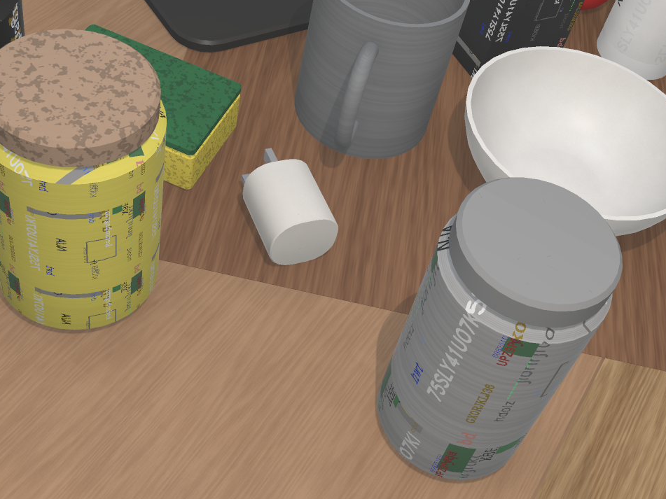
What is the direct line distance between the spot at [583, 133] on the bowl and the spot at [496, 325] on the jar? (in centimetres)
30.9 cm.
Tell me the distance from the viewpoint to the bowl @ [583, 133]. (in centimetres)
65 cm.
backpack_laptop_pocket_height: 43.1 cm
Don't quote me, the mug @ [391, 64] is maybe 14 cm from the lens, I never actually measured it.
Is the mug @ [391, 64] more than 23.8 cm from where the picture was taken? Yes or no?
Yes.
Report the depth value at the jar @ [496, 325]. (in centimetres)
38.1 cm.
